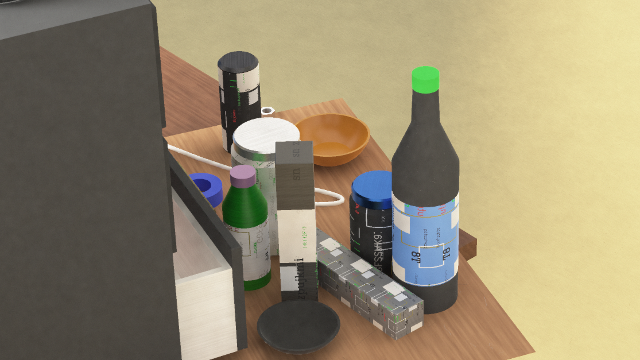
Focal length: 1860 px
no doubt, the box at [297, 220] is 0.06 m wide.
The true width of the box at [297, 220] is 0.06 m.
